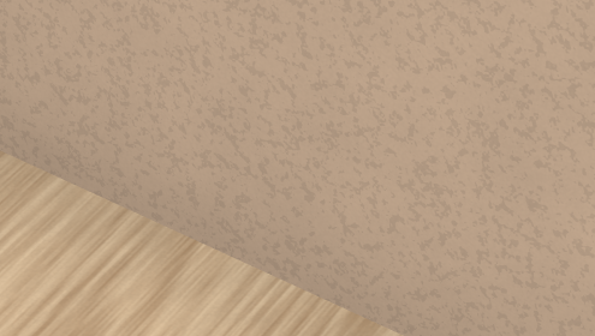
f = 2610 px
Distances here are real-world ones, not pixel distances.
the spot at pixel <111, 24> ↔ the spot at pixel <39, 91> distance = 0.035 meters
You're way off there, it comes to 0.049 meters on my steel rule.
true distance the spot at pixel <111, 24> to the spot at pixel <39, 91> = 0.049 meters
